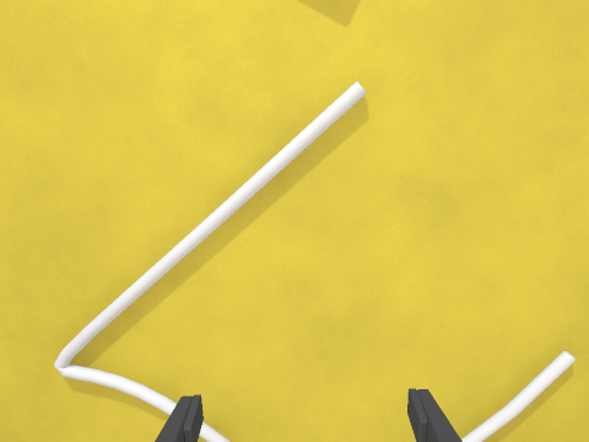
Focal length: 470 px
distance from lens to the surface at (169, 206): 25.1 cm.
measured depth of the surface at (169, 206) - 25.1 cm
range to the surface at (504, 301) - 25.3 cm
